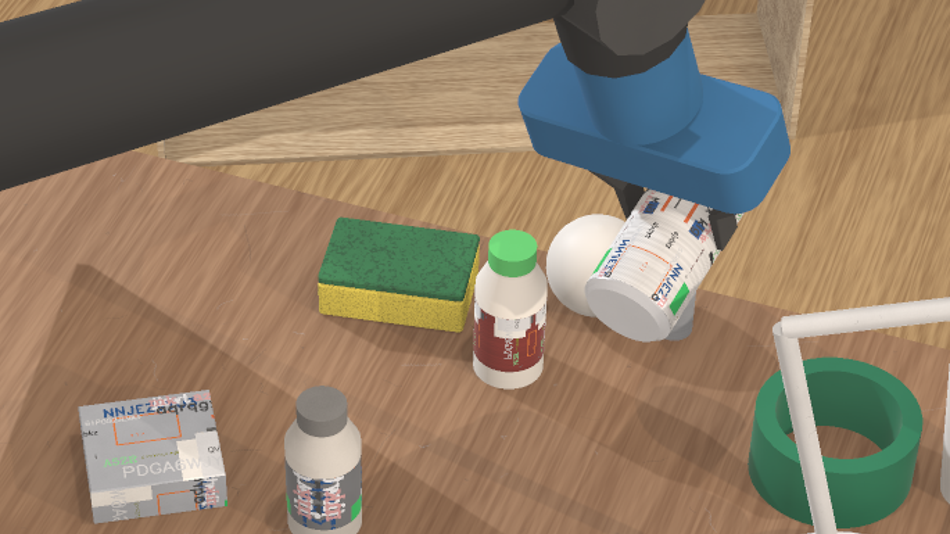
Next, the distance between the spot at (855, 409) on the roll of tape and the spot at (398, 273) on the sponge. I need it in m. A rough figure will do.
0.3 meters
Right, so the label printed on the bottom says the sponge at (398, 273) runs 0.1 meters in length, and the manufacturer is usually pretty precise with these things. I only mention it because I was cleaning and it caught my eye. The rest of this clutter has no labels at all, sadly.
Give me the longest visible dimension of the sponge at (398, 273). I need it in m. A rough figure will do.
0.1 meters
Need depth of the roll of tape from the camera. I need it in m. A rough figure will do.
1.6 meters
